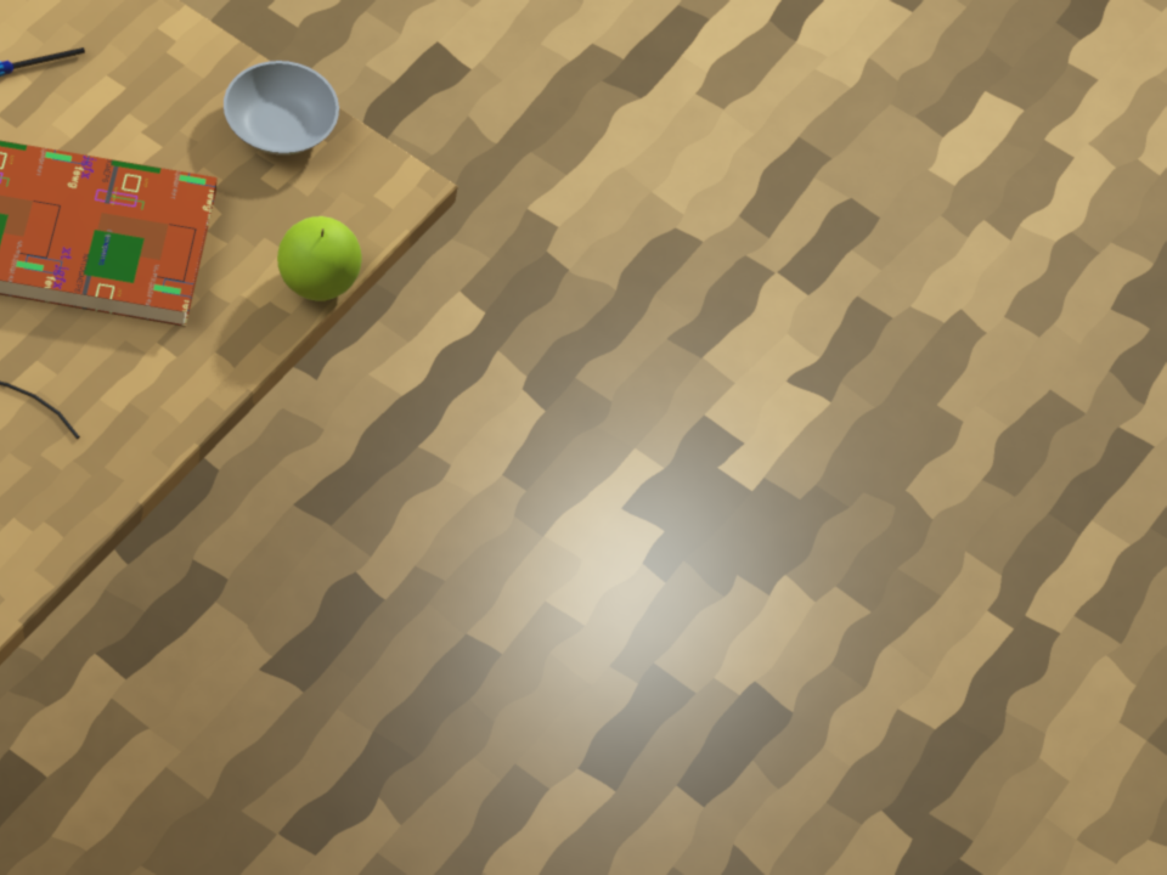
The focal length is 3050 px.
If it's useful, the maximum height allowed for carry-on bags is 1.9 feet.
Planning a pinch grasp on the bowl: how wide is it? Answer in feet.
0.4 feet
